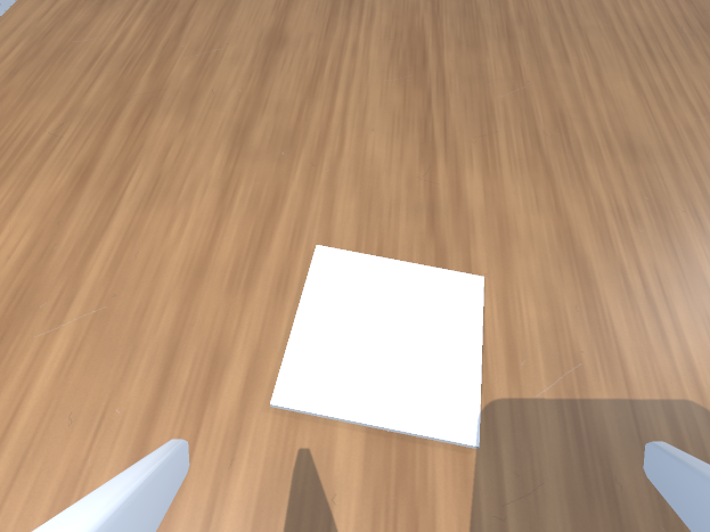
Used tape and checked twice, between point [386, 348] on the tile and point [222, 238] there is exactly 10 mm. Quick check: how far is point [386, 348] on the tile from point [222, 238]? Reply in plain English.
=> That 10 mm doesn't fit this picture. I'd estimate 10 centimeters.
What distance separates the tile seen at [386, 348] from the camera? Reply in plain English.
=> 22.3 centimeters or so.
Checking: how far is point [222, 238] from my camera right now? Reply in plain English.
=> 25.6 centimeters, roughly.
